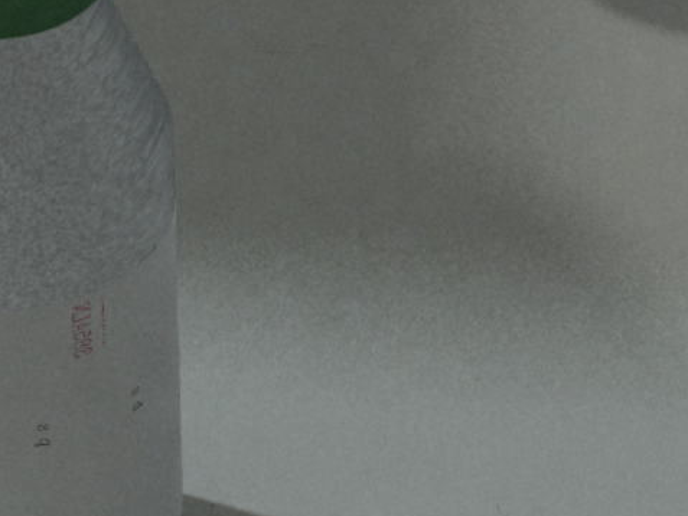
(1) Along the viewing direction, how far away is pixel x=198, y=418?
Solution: 500 mm.
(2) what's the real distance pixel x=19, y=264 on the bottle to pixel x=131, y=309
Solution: 23 mm.
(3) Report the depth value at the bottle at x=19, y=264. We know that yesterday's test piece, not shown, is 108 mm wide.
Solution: 399 mm.
